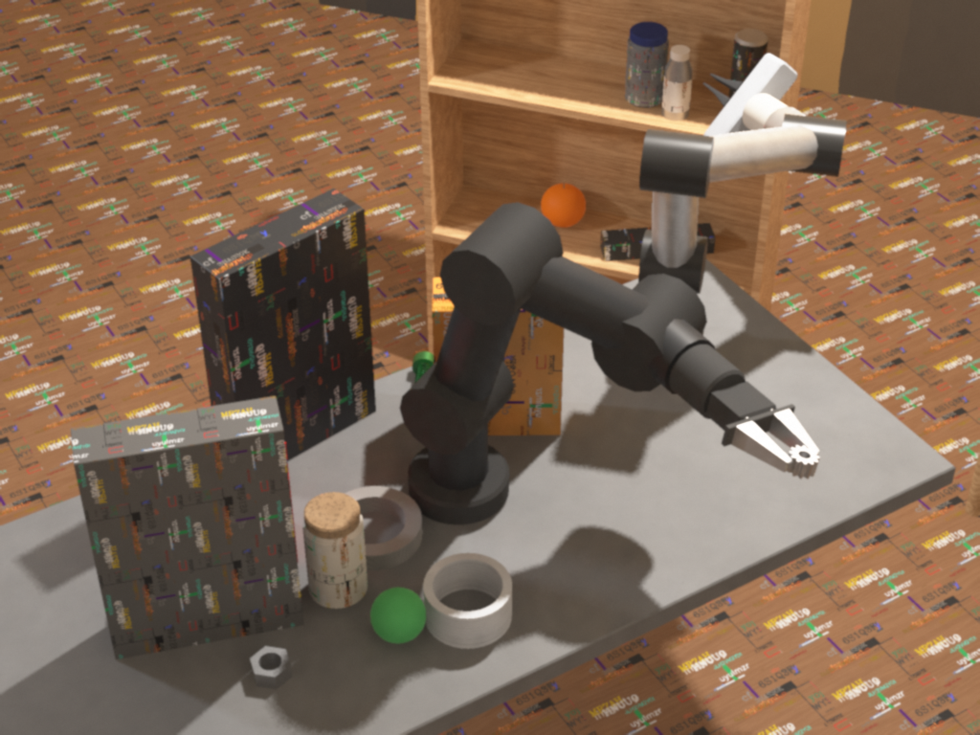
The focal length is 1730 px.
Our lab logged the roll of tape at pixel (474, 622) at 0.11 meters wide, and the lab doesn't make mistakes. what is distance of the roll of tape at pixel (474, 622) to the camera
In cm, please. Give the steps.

Actual size = 11.0 cm (given)
Edge pixels: (424, 601), (511, 601)
Size in the image = 511 - 424 = 87 px
Depth = focal length * actual size / size in the image = 1730 * 11.0 / 87 = 218.7 cm
